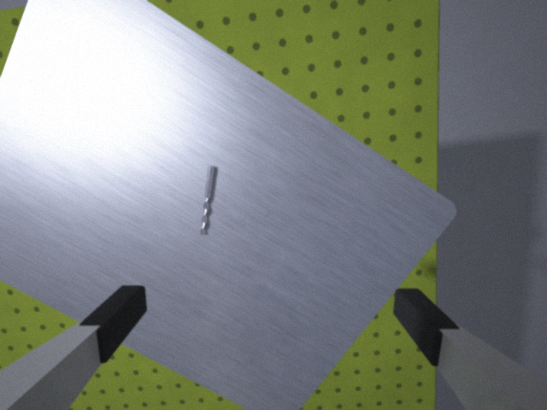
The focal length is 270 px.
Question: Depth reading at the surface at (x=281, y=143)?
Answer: 10.1 inches

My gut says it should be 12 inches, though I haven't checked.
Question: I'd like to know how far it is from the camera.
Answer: 10.1 inches

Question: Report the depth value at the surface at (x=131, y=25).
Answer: 9.4 inches

